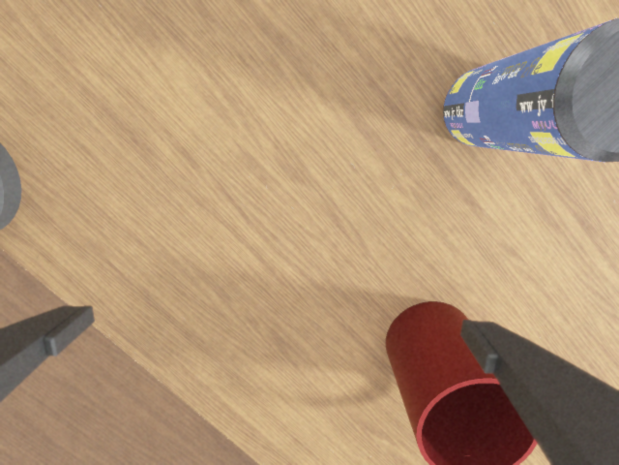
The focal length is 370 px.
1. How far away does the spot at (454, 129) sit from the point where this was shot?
Close to 25.5 centimeters.
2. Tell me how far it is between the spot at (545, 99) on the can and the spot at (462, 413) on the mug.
Close to 23.2 centimeters.
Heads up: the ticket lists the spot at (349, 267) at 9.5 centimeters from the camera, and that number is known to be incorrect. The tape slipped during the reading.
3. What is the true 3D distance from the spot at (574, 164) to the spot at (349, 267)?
Looks like 18.4 centimeters.
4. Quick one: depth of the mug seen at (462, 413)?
Somewhere near 28.2 centimeters.
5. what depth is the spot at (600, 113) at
Looks like 14.1 centimeters.
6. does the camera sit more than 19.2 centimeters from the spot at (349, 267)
yes
